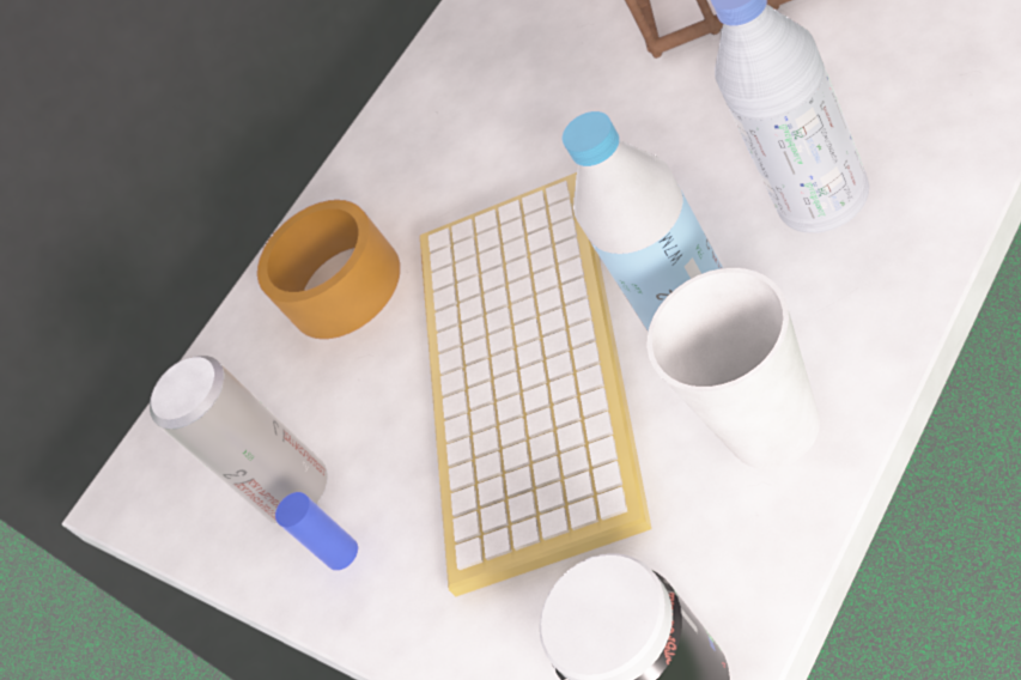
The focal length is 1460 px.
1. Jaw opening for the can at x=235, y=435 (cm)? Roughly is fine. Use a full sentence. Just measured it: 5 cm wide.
The can at x=235, y=435 has a width of 5 cm.
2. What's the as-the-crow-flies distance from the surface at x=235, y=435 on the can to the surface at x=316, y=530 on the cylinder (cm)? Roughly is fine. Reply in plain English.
Straight-line distance, the surface at x=235, y=435 on the can to the surface at x=316, y=530 on the cylinder: 8 cm.
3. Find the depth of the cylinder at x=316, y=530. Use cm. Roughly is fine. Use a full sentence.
The cylinder at x=316, y=530 has a depth from the camera of 89 cm.
